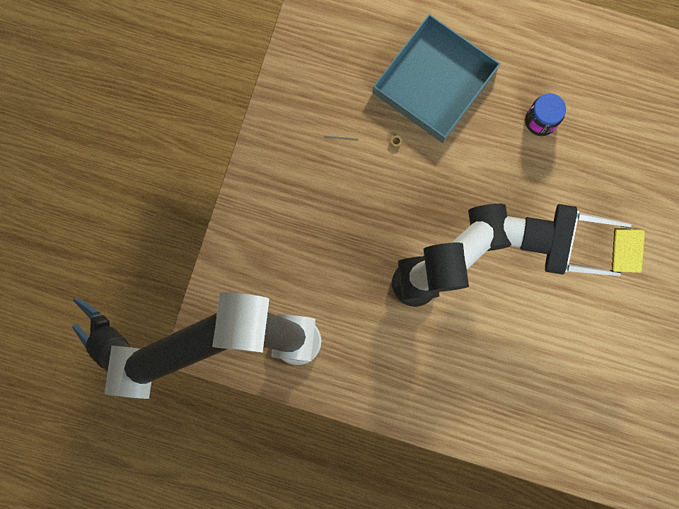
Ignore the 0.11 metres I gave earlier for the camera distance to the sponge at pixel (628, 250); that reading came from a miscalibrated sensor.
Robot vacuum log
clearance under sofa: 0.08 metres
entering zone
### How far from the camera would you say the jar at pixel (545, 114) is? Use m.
1.95 metres

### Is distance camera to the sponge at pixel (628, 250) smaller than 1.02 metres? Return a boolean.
false

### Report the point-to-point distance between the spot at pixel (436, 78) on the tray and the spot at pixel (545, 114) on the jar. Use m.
0.28 metres

